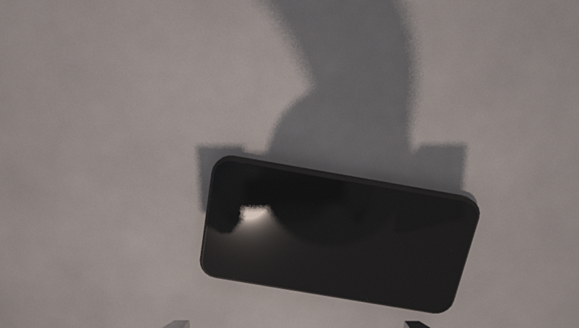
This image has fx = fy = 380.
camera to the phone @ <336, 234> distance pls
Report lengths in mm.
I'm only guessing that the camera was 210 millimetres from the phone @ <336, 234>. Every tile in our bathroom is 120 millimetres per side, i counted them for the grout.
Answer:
Approximately 205 millimetres
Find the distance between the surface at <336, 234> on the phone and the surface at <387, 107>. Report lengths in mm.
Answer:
Approximately 73 millimetres
